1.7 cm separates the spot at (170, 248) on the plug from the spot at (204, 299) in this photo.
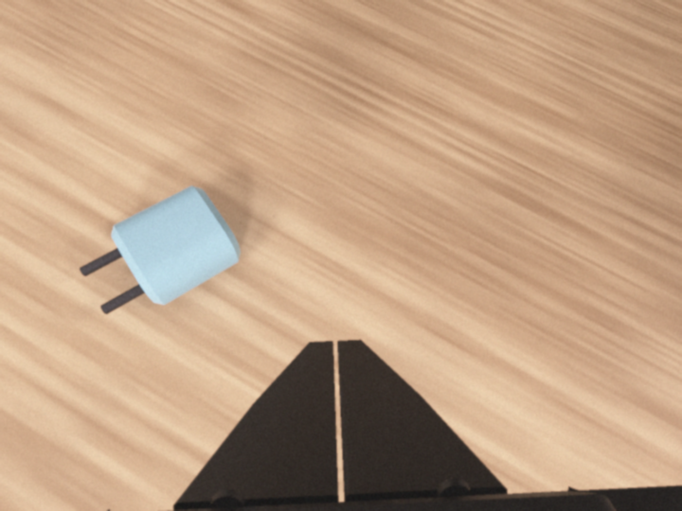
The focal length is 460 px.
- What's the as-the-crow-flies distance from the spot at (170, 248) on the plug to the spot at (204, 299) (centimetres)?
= 1.7
